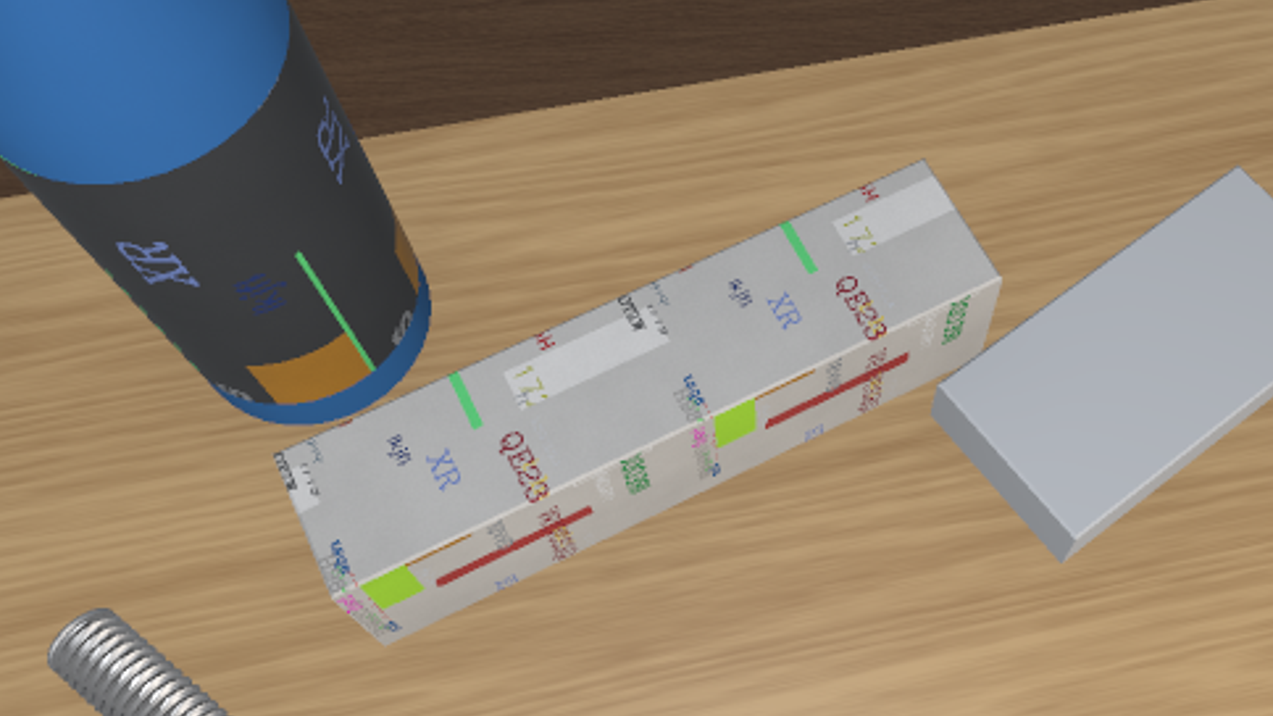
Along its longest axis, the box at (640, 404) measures 18 cm.
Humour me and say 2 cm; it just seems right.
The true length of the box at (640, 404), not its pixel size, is 18 cm.
